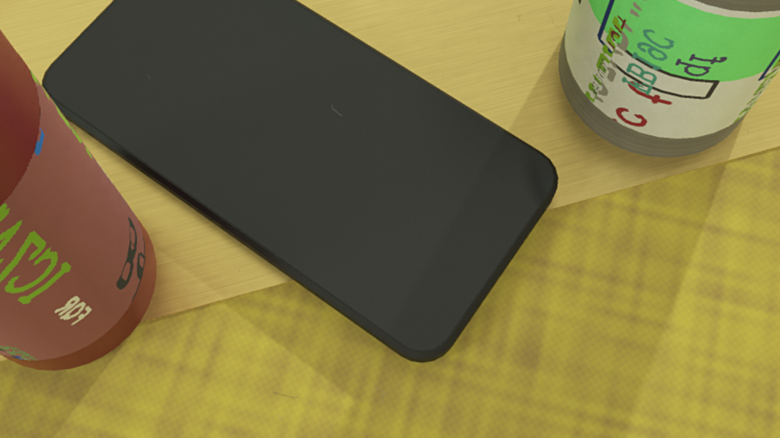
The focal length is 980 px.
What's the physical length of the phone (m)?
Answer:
0.156
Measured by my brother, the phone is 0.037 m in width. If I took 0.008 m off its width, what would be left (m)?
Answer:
0.029
